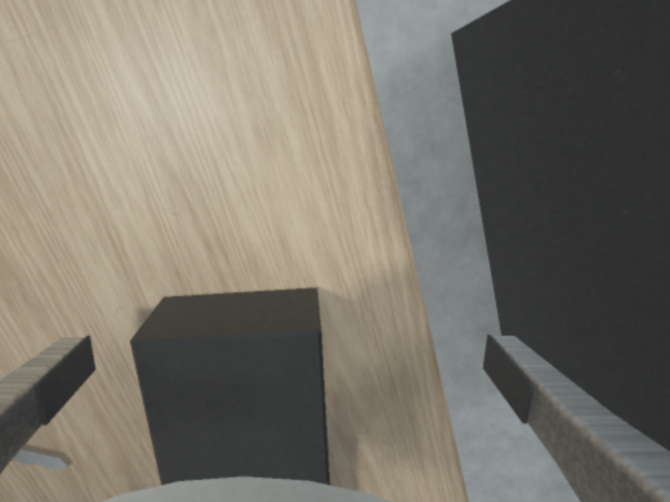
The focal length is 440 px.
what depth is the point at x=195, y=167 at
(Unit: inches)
approx. 5.2 in
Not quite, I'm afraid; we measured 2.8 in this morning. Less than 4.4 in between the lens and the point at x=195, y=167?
yes
